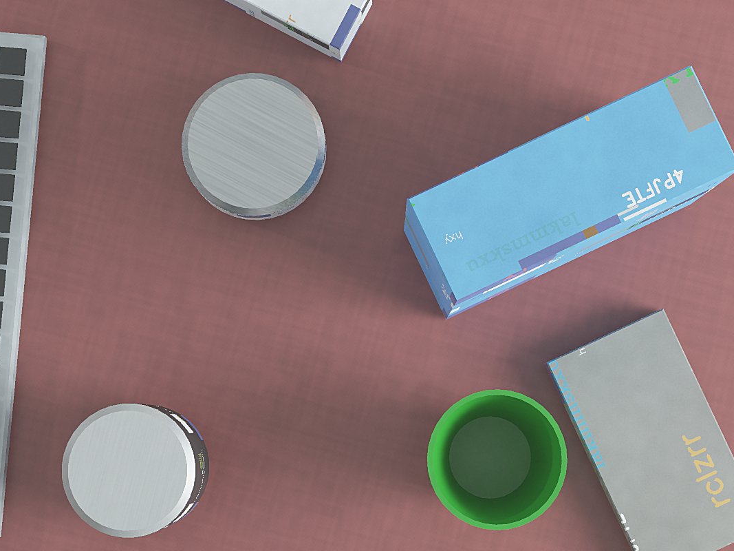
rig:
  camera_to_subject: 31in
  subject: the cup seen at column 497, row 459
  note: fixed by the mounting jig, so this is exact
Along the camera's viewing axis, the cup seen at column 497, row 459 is 31in out.
